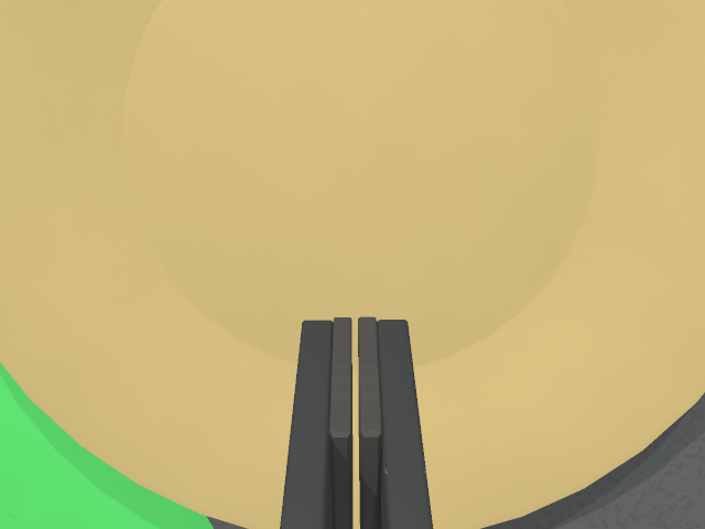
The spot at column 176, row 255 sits 9 in from the camera.
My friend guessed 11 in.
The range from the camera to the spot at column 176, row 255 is 9 in.
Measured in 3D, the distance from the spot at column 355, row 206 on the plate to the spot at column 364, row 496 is 6 in.
